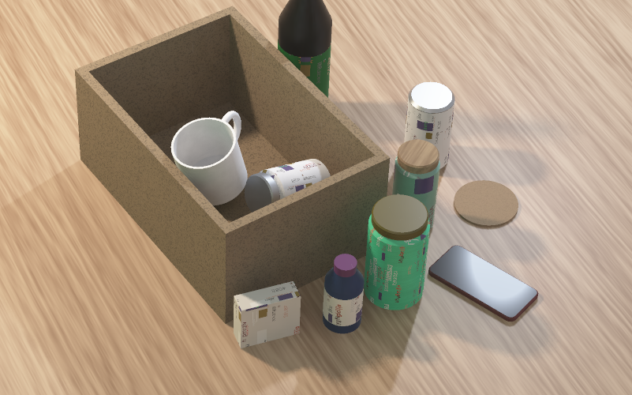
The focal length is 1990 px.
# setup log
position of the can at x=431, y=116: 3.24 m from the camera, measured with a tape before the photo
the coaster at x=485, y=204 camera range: 3.28 m
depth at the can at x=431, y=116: 3.24 m
